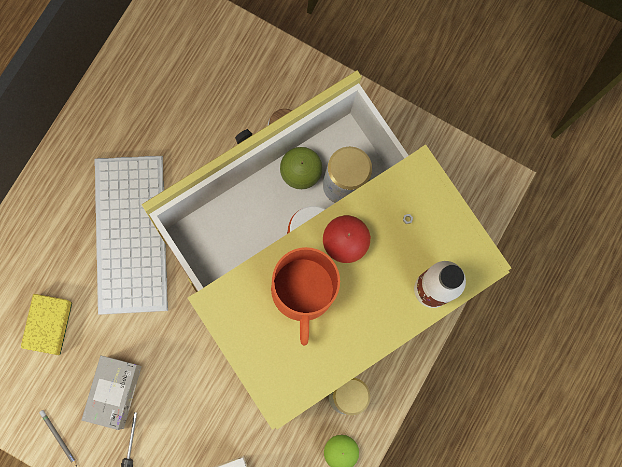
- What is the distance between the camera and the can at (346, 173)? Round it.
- 1.4 m.
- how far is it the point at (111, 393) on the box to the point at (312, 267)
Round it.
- 0.6 m.
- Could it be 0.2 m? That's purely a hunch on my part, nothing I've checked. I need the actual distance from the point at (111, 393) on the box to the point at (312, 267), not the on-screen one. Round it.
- 0.6 m.
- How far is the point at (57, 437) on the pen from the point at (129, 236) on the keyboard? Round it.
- 0.4 m.
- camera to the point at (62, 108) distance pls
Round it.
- 1.9 m.
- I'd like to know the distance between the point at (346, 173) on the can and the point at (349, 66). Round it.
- 1.5 m.
